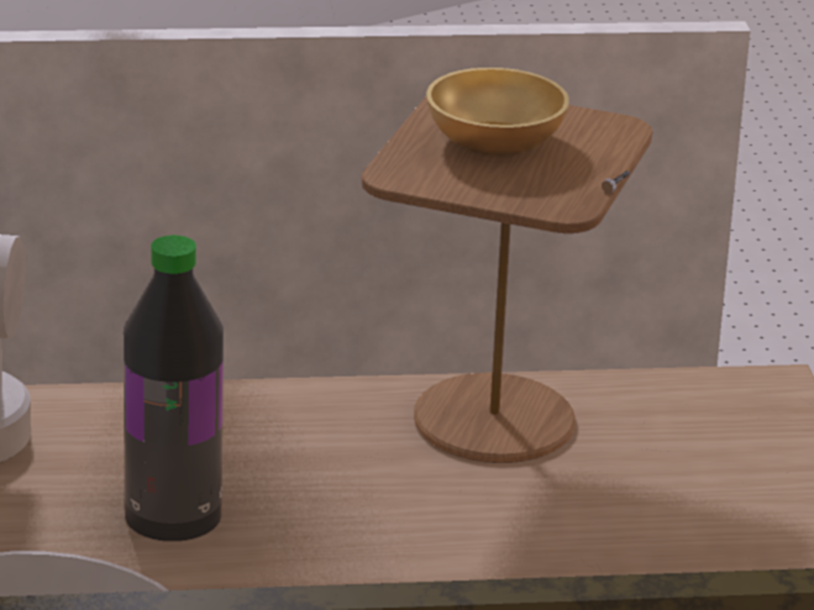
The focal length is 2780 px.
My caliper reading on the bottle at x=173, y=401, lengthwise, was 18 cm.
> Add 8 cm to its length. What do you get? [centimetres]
That would be 26 cm.
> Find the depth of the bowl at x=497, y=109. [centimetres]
That's 165 cm.
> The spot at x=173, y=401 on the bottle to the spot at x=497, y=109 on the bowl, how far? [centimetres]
Straight line: 27 cm.
